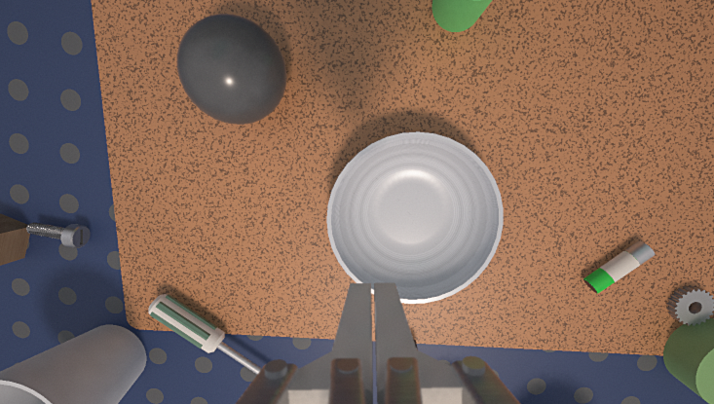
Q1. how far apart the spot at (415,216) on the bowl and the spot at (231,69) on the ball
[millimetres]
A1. 161 millimeters

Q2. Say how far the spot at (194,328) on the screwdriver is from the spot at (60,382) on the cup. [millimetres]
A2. 83 millimeters

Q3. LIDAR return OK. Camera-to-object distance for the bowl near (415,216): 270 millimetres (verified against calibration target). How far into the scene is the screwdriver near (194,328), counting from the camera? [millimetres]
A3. 281 millimeters

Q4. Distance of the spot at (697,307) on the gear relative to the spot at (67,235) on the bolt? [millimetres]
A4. 507 millimeters

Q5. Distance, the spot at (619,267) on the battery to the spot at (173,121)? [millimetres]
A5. 364 millimeters

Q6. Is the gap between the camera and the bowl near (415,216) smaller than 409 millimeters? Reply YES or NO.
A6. YES

